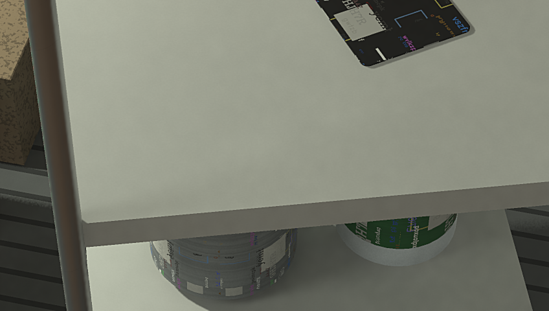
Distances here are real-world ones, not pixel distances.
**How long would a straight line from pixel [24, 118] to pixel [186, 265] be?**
371 millimeters

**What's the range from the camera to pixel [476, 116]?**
708 millimeters

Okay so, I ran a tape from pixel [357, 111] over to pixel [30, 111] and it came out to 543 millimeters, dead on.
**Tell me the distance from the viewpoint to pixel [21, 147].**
1201 millimeters

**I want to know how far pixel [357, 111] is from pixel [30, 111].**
543 millimeters

